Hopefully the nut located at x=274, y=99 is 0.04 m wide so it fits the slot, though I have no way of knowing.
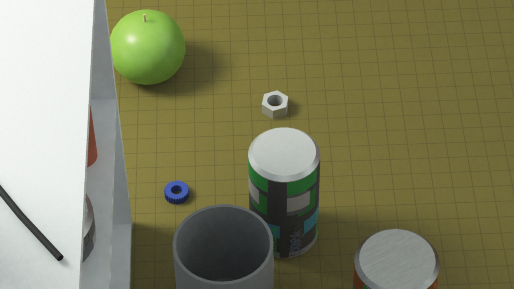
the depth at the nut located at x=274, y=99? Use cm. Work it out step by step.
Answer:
True span ≈ 2.7 cm
Opposite edges: (262, 104), (288, 104)
Span in pixels = 288 - 262 = 26 px
Focal length ≈ 1460 px
Depth = focal length · true span / span in pixels = 1460 · 2.7 / 26 = 151.6 cm
